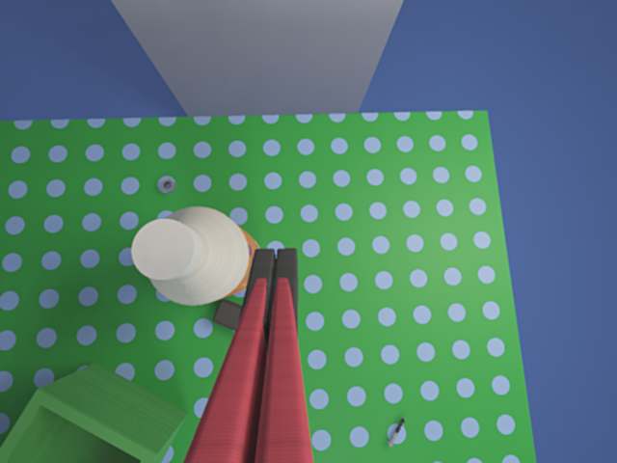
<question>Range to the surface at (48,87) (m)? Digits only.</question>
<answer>1.071</answer>
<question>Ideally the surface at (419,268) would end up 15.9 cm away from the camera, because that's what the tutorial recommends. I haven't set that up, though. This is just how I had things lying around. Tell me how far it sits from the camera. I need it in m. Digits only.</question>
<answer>0.318</answer>
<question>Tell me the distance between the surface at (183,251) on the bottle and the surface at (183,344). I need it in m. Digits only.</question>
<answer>0.19</answer>
